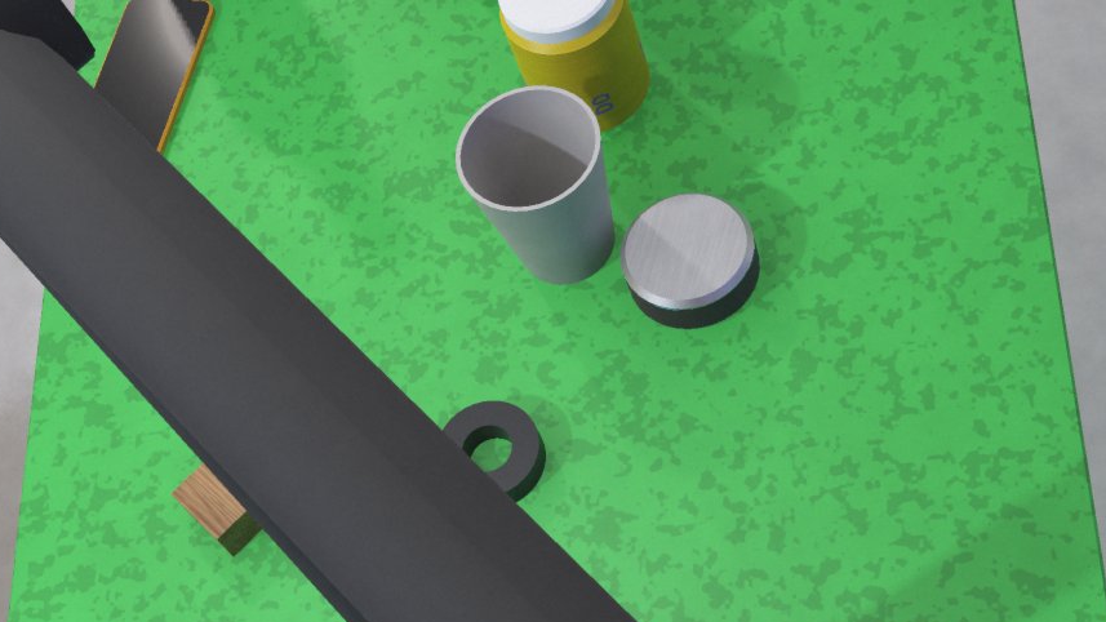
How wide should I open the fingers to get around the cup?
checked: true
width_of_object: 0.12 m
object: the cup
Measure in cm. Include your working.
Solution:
Actual size = 12.0 cm (your figure)
There's nothing to calculate: the width is 12.0 cm.
